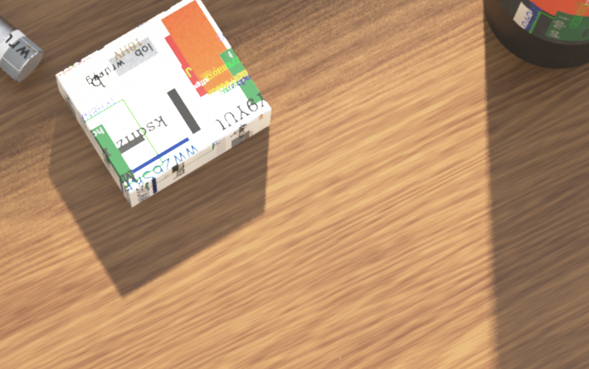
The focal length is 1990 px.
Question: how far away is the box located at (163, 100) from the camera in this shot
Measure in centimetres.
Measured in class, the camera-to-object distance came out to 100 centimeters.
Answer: 100 cm

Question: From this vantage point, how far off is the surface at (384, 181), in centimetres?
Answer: approximately 102.5 cm

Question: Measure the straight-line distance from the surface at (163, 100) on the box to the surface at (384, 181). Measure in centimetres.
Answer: approximately 12.2 cm

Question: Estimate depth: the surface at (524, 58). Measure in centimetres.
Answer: approximately 104.1 cm

